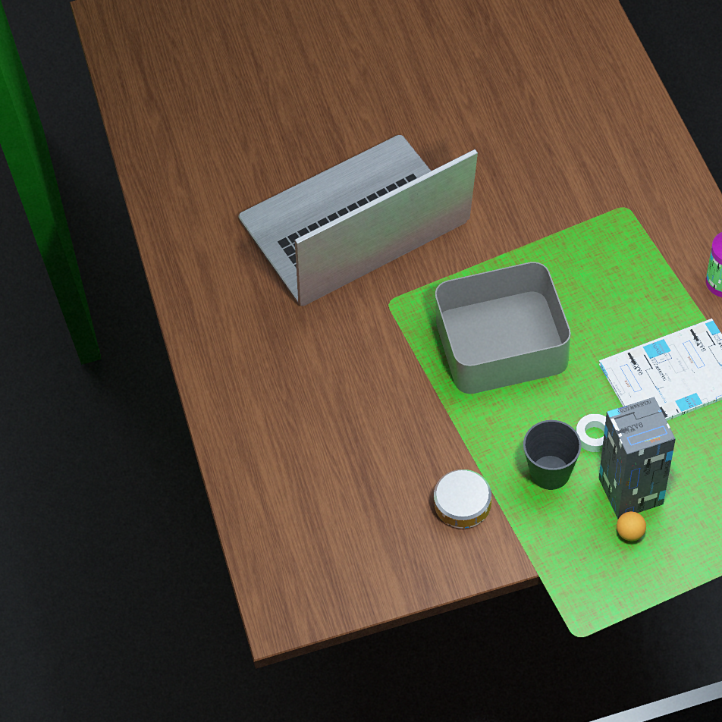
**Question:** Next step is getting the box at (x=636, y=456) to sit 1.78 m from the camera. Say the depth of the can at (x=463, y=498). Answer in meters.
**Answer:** 2.51 m

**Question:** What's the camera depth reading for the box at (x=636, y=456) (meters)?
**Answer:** 2.36 m

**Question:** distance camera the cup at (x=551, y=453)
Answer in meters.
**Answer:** 2.57 m

